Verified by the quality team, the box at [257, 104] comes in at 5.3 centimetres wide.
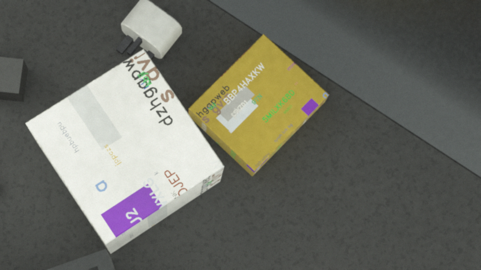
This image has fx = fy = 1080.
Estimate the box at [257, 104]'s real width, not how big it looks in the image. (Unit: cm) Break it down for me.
Physical size ≈ 5.3 cm (as stated)
No estimate is needed, so the answer is 5.3 cm.
